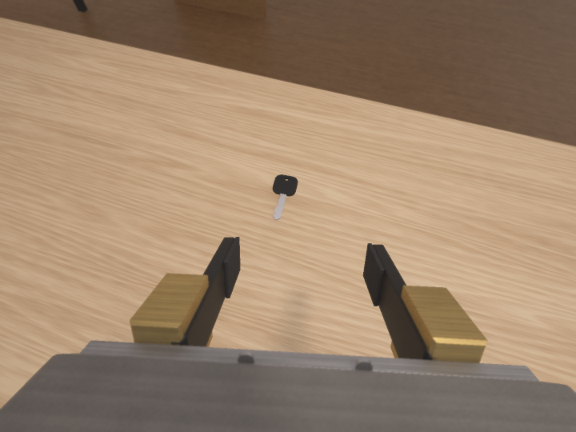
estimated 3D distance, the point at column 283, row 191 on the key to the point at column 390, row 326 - 205mm
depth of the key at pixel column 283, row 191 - 307mm
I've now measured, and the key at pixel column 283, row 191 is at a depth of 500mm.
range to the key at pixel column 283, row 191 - 500mm
